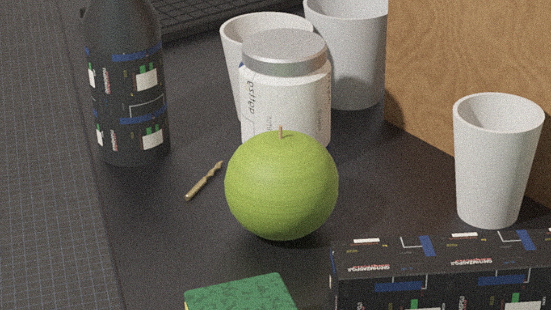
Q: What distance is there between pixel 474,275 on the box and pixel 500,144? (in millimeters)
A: 108 mm
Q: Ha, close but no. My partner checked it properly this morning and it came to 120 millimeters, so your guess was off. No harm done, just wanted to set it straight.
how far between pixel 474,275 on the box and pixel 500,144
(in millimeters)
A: 120 mm
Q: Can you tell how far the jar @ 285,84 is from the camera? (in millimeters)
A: 786 mm
